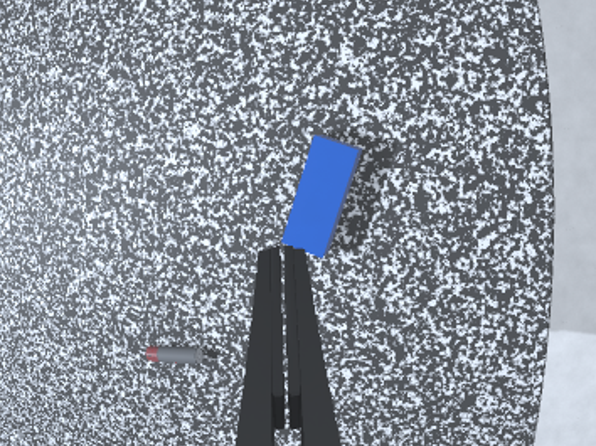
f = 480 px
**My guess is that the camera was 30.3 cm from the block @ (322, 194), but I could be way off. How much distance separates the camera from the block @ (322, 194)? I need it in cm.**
31.4 centimeters

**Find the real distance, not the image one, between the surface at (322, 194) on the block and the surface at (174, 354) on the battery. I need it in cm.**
18.9 centimeters

